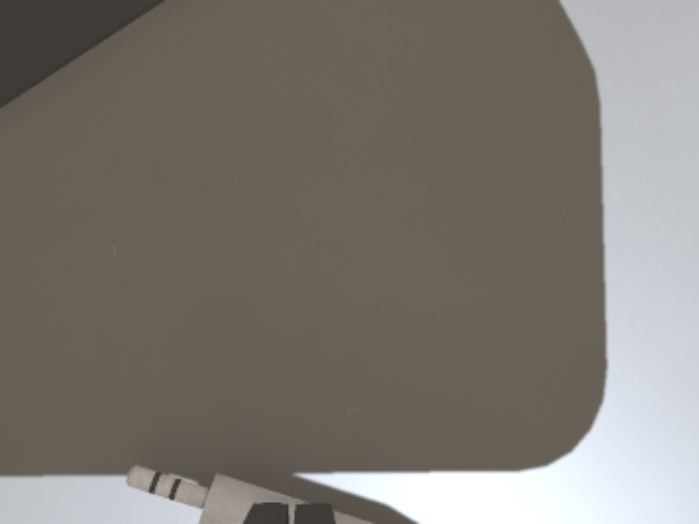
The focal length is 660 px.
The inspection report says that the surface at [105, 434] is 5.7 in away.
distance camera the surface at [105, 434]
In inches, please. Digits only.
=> 5.7
